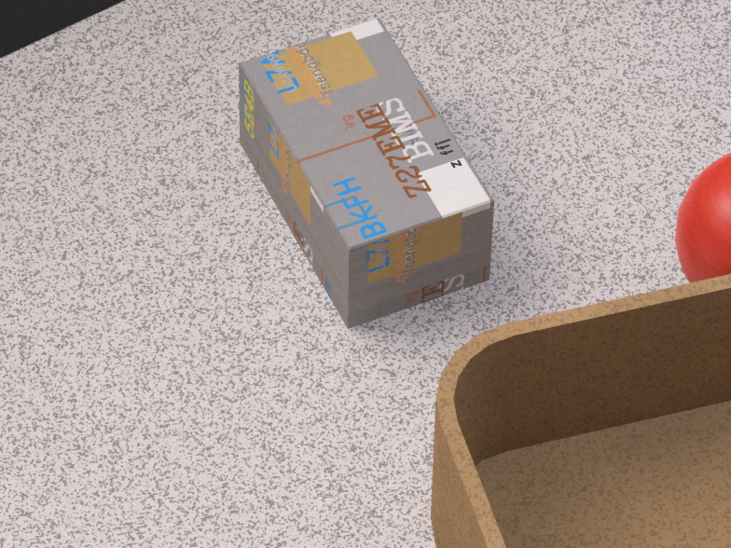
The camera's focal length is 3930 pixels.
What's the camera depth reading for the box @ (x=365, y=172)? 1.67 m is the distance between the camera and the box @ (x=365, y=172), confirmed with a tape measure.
1.67 m
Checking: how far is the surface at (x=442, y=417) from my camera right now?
Roughly 1.55 m
